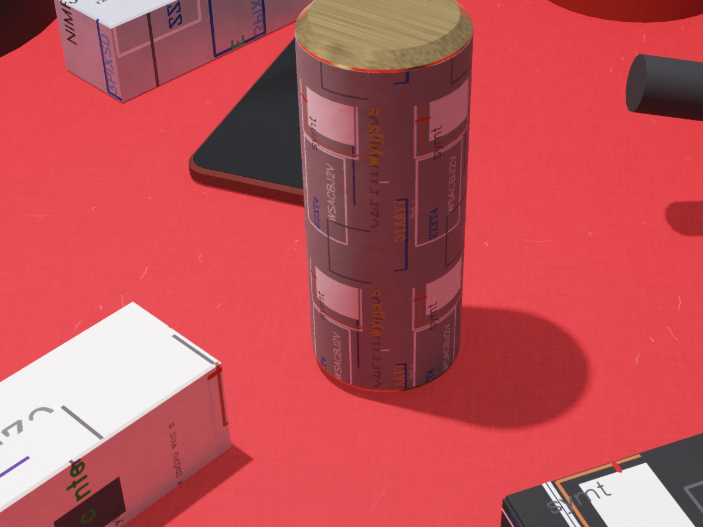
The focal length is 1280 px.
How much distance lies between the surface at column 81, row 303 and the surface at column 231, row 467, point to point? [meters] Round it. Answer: 0.11 meters.
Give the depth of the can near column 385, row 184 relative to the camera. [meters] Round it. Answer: 0.38 meters.
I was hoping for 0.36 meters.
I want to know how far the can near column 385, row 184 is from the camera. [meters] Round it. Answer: 0.38 meters.
